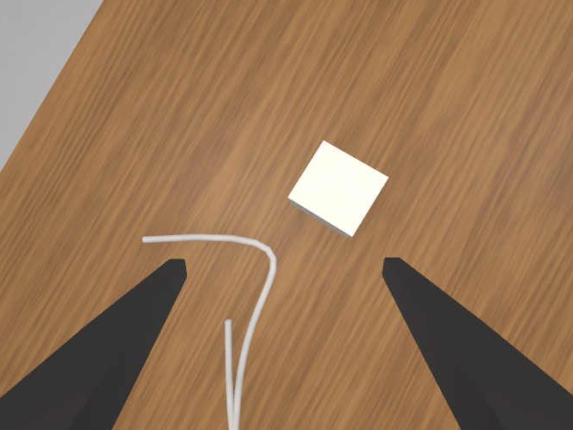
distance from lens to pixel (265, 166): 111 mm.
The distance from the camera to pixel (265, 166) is 111 mm.
